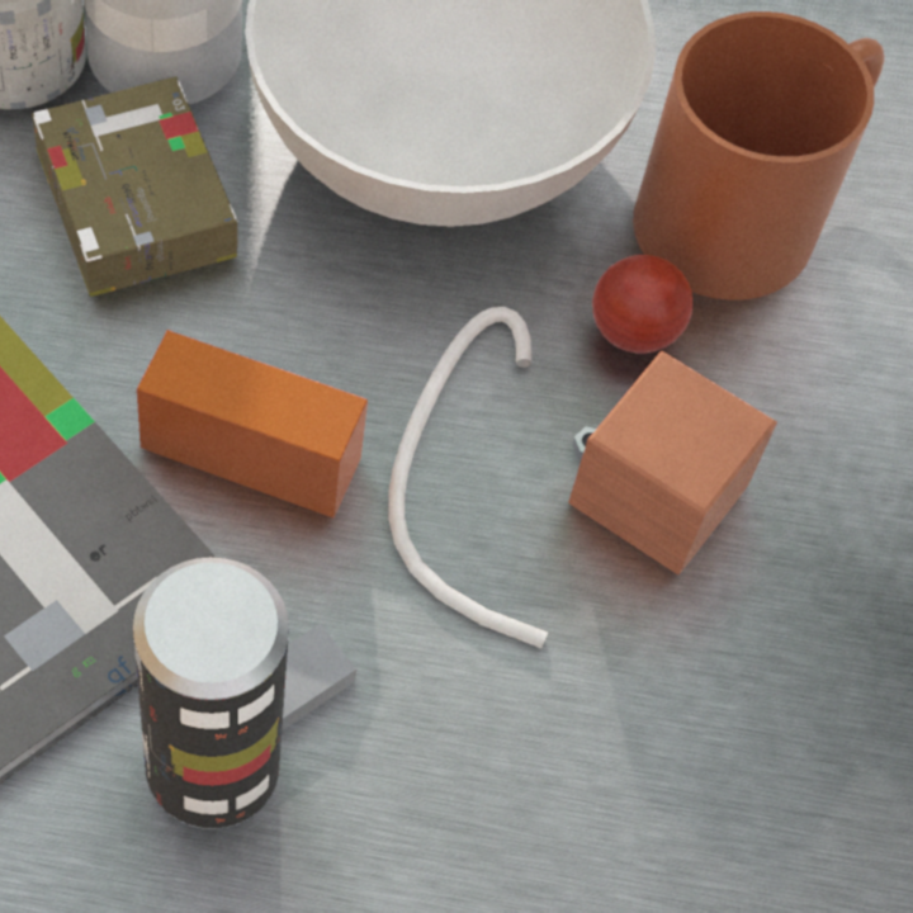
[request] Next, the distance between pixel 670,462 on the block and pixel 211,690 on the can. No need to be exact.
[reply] 24cm
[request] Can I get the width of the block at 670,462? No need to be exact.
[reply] 6cm
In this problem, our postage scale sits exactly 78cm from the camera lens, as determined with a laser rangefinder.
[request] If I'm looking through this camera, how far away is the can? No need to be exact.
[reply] 66cm
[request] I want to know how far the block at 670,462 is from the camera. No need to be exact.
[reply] 79cm
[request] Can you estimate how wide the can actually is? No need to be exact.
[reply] 5cm
